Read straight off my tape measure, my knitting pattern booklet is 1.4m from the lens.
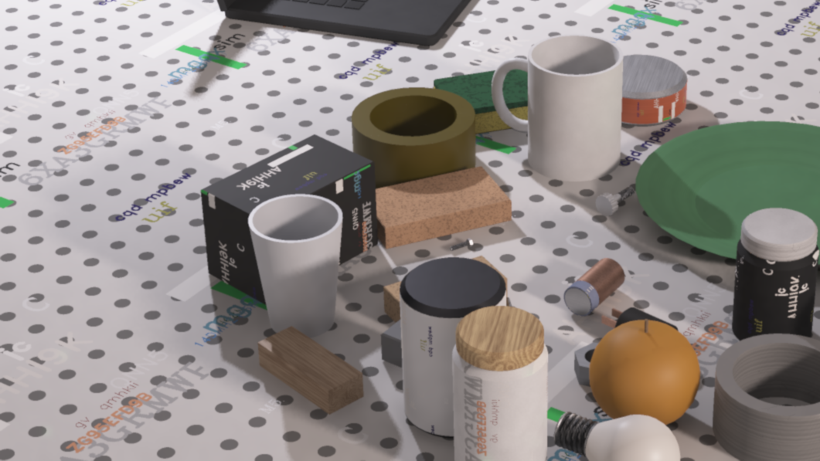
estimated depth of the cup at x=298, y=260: 1.45m
